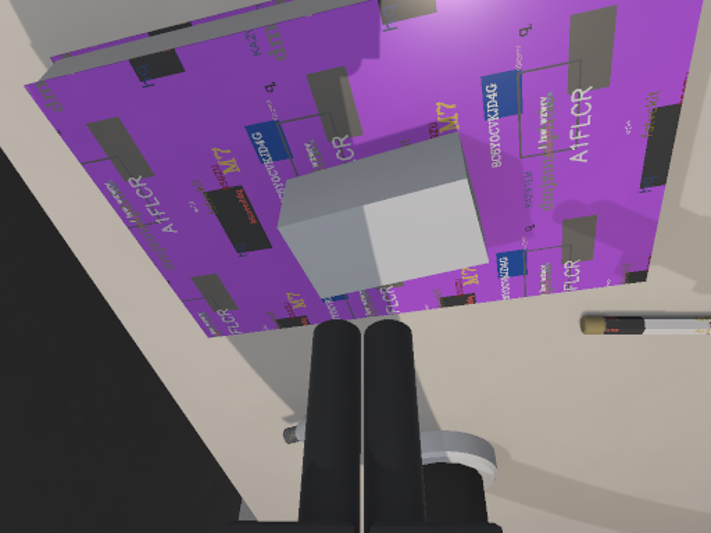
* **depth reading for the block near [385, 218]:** 0.197 m
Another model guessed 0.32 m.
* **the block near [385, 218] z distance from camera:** 0.197 m
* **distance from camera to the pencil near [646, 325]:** 0.306 m
